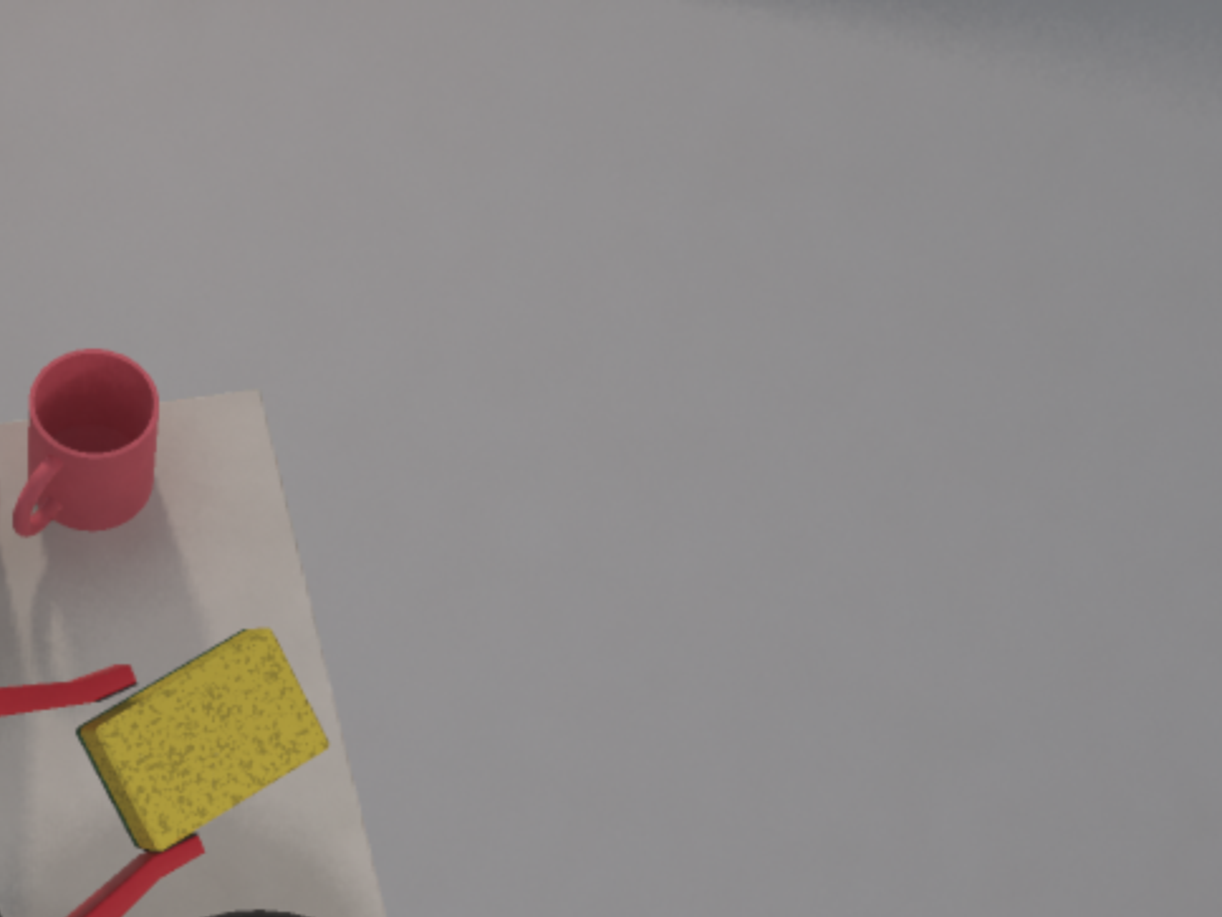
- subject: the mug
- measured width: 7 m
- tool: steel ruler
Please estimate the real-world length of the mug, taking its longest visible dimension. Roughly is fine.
That's around 10 cm.
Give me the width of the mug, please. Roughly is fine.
I think there's been a mix-up: it looks like 7 cm, not 7 m.
